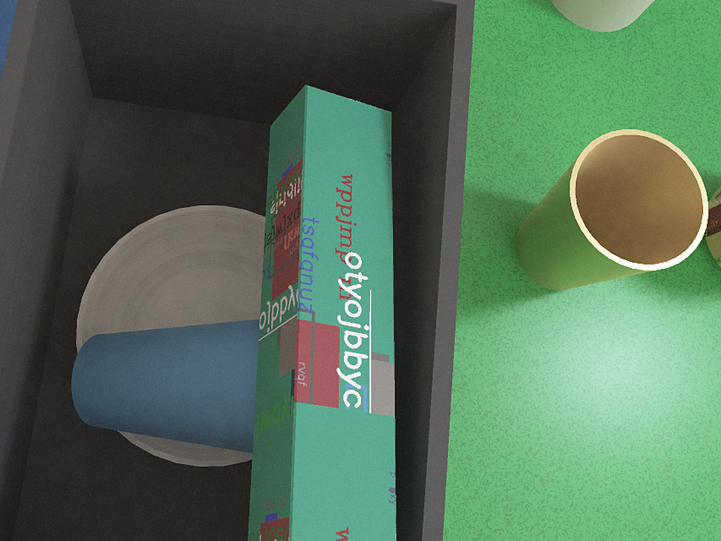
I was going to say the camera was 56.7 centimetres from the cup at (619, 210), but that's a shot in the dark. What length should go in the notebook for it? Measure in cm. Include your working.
Depth ~ 49.4 cm
Edges: (520, 225), (703, 185)
Size in the image = sqrt((703 - 520)**2 + (225 - 185)**2) = 187 px
Focal length ~ 840 px
Real size = depth * size in the image / focal length = 49.4 * 187 / 840 = 11.0 cm
